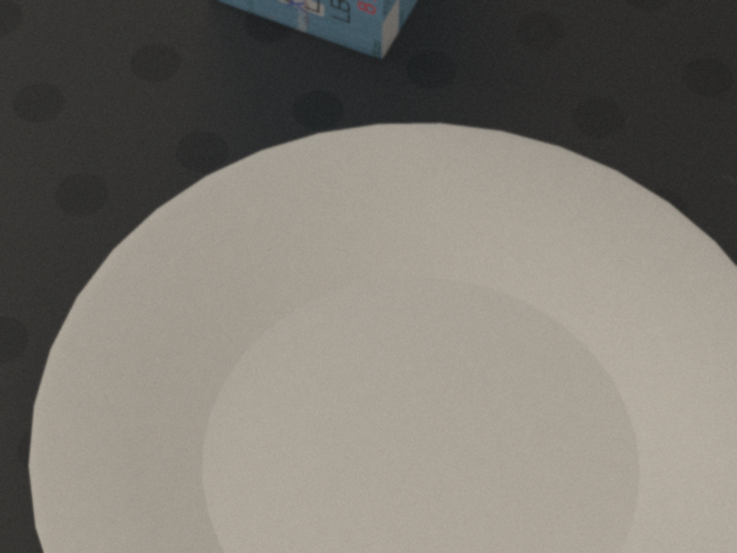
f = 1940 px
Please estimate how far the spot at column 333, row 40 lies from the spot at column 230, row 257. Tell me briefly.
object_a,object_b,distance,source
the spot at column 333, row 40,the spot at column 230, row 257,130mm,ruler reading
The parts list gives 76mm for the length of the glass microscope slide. 130mm
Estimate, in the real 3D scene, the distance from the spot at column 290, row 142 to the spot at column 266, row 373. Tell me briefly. It comes to 98mm.
